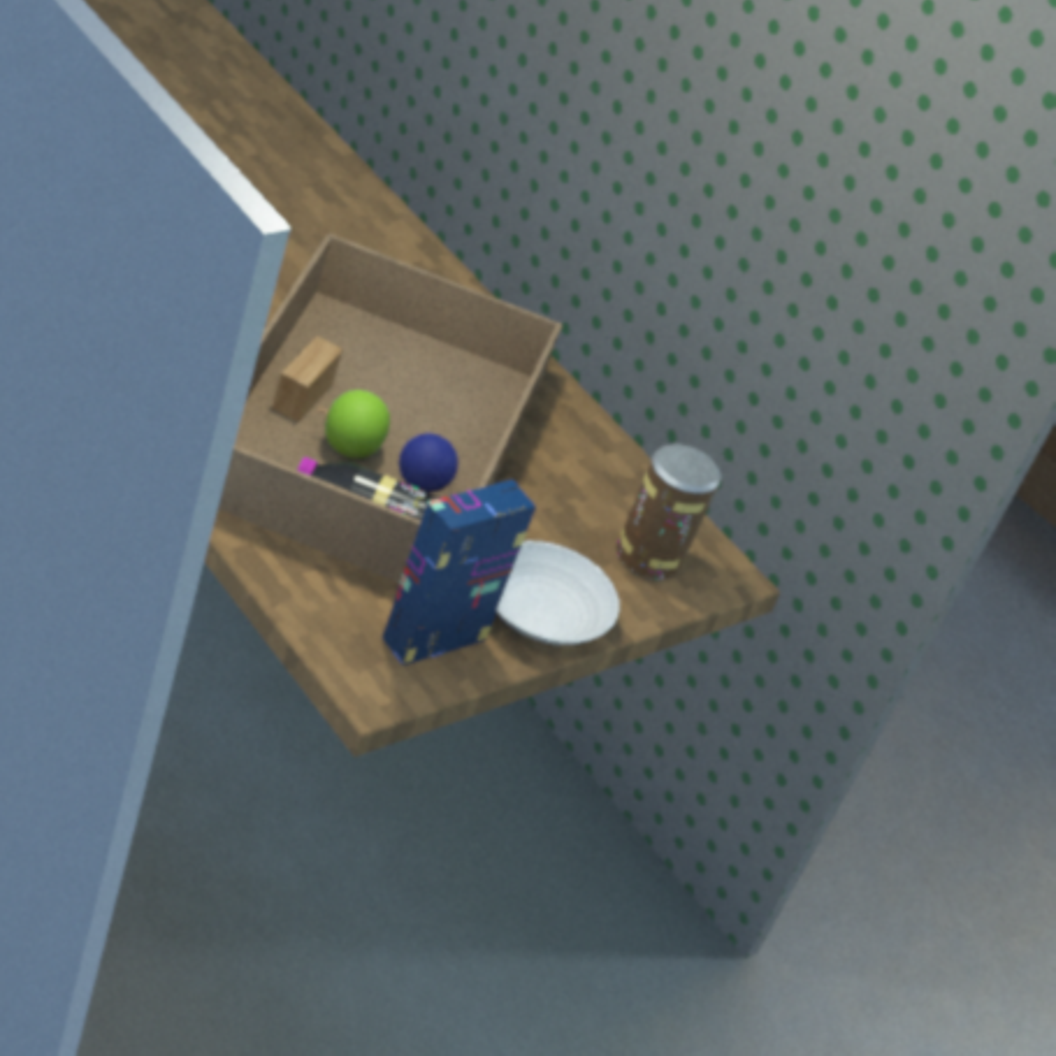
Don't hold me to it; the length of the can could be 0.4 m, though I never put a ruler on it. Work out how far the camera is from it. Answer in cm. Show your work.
Actual span ≈ 13.4 cm
Edges: (641, 576), (695, 448)
Apparent span = √((695 − 641)² + (576 − 448)²) = 139 px
Focal length ≈ 2320 px
Distance from the camera = focal length × actual span ÷ apparent span = 2320 × 13.4 ÷ 139 = 223.7 cm
